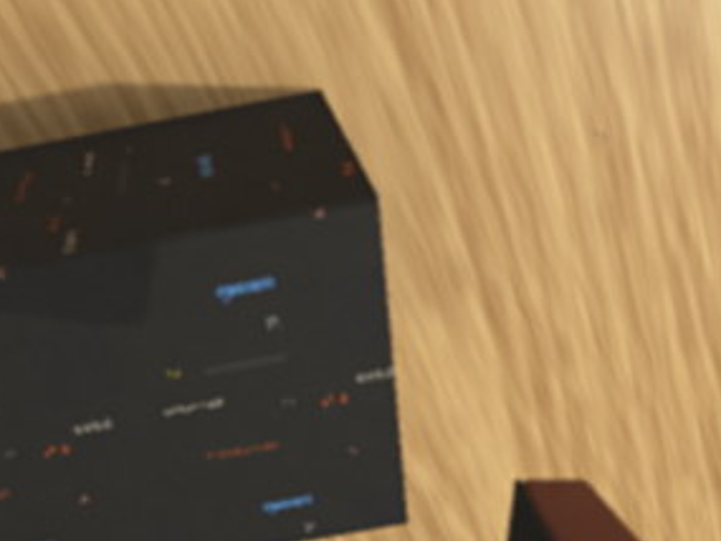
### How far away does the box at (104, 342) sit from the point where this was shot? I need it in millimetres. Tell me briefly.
That's 148 millimetres.

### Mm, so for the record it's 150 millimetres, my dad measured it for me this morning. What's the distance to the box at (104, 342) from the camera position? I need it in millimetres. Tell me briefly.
It's 150 millimetres, as stated.

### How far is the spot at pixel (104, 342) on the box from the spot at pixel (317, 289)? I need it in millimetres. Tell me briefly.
43 millimetres

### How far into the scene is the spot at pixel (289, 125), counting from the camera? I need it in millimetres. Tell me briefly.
Depth: 181 millimetres.

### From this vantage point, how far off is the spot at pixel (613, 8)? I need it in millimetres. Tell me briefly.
206 millimetres from the camera.

